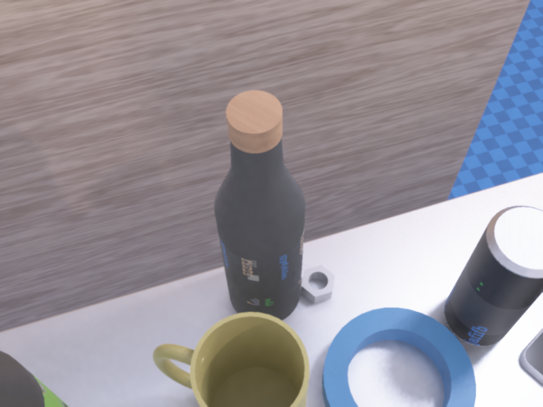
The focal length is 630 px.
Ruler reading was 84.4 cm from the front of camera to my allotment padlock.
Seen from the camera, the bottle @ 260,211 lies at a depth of 37.8 cm.
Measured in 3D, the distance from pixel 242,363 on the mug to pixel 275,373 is 2.9 cm.
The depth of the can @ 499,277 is 40.5 cm.
